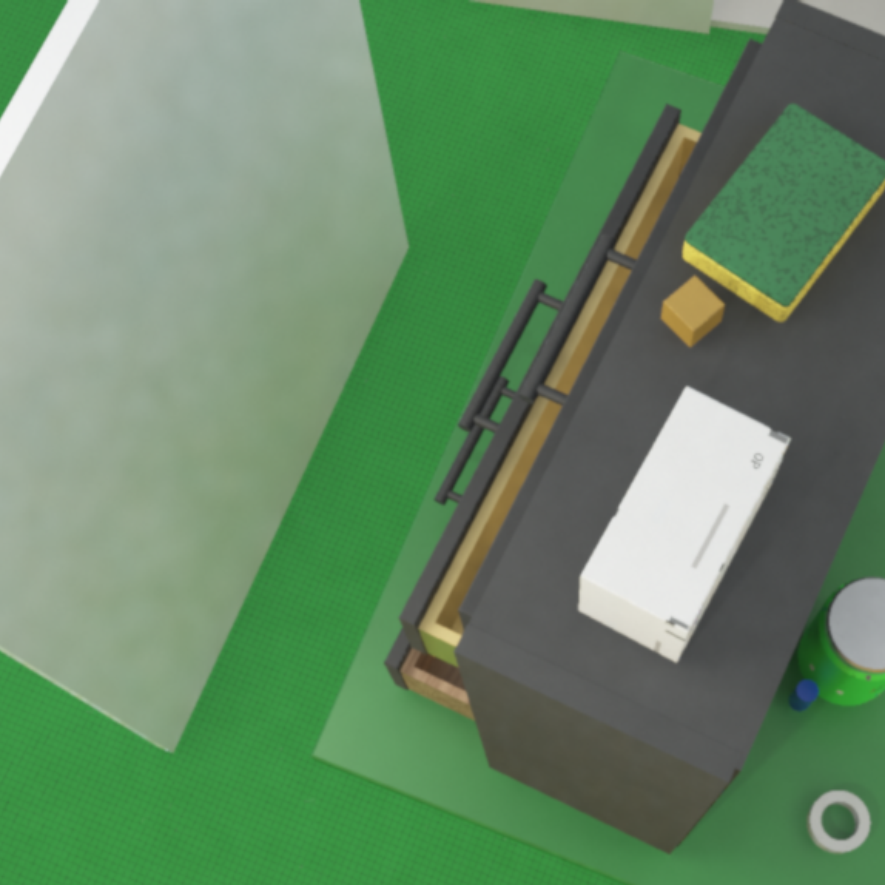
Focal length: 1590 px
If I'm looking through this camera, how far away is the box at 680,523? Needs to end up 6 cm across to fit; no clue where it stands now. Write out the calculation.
Real size ≈ 6.4 cm
Edge pixels: (626, 493), (735, 551)
Apparent size = √((735 - 626)² + (551 - 493)²) = 123 px
Distance = focal length · real size / apparent size = 1590 · 6.4 / 123 = 82.7 cm
